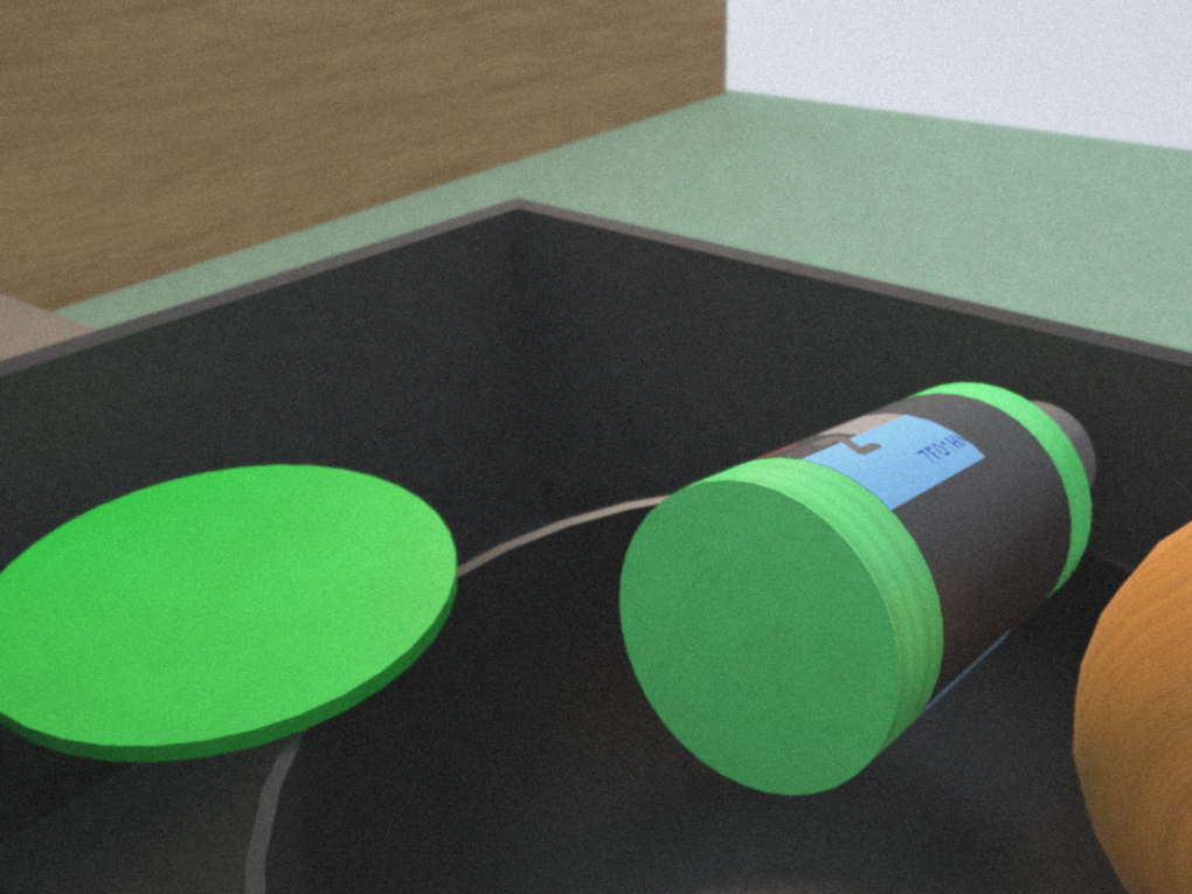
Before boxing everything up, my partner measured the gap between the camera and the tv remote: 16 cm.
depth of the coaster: 22.9 cm
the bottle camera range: 15.8 cm
